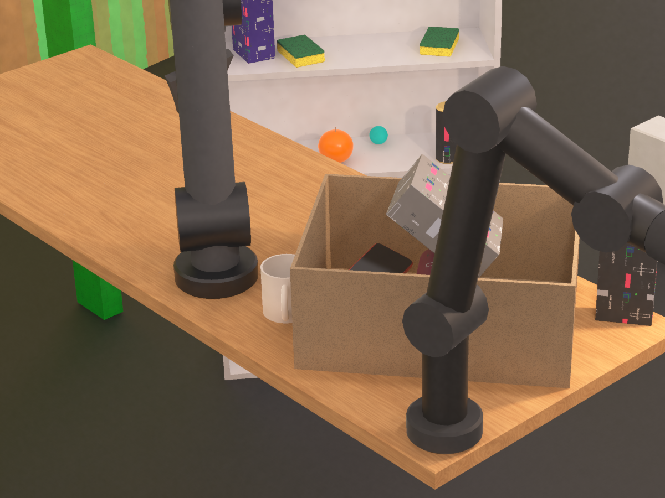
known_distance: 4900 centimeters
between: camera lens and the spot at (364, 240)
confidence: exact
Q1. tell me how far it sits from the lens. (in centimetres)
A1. About 263 centimeters, going by the photo. Is 4900 centimeters a typo?

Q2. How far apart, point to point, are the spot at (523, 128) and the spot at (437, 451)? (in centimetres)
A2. about 50 centimeters

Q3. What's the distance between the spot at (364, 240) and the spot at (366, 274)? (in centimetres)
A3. about 32 centimeters

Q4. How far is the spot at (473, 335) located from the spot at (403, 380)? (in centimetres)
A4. about 13 centimeters

